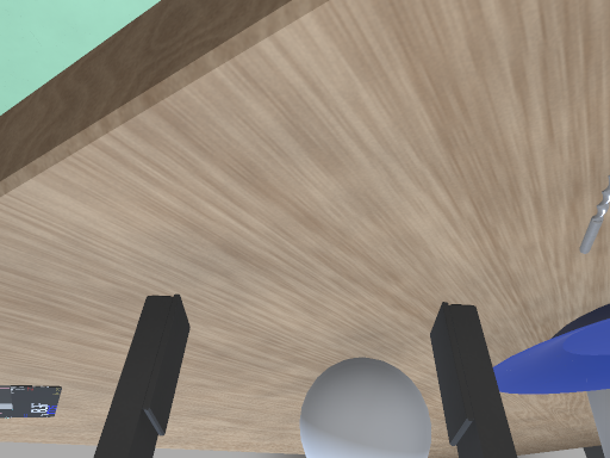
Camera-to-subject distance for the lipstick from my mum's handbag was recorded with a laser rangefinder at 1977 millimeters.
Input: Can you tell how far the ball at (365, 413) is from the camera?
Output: 206 millimeters
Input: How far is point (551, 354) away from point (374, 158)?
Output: 215 millimeters
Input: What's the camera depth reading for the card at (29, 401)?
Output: 261 millimeters
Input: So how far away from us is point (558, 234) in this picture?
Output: 142 millimeters
